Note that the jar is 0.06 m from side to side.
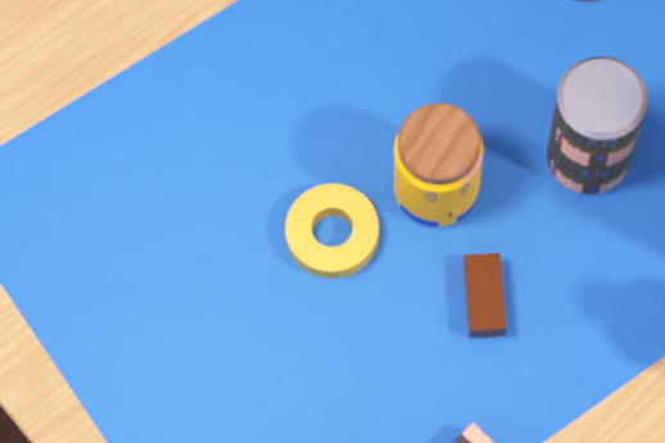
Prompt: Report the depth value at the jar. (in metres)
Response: ~1.42 m

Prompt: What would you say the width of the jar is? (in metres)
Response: 0.06 m

